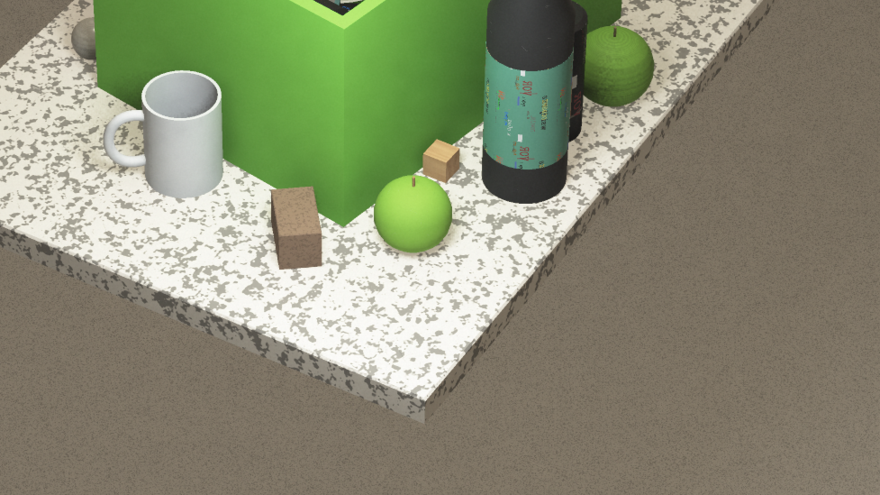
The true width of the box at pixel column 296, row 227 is 0.04 m.
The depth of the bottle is 3.09 m.
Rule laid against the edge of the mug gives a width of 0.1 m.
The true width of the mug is 0.1 m.
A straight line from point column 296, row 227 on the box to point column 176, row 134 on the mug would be 0.13 m long.
